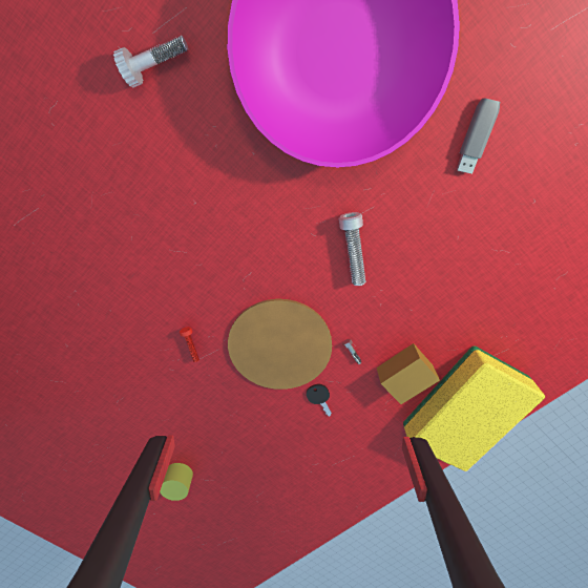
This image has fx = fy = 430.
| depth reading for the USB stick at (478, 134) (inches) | 12.4 |
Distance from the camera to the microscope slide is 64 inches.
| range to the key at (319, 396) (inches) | 17 |
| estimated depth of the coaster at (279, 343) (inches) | 15.9 |
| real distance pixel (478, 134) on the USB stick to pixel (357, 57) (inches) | 4.1 |
